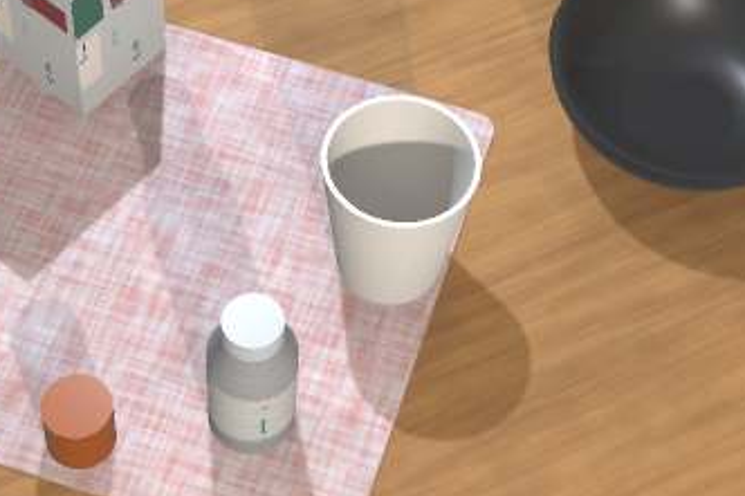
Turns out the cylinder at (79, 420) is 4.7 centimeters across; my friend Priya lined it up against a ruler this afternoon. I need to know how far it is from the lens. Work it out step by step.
Real size ~ 4.7 cm, as given
Edges: (43, 421), (113, 421)
Apparent size = 113 - 43 = 70 px
Focal length ~ 1890 px
Depth = focal length * real size / apparent size = 1890 * 4.7 / 70 = 126.9 cm
